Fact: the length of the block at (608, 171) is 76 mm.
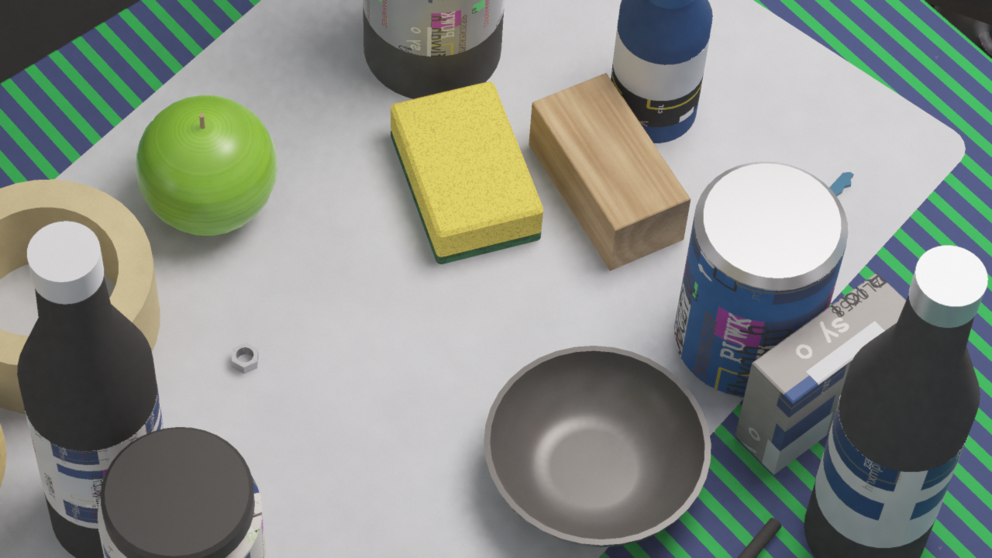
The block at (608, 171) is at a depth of 1023 mm.
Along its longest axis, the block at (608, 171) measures 76 mm.
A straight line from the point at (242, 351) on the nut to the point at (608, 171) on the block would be 161 mm long.
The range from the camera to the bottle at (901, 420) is 868 mm.
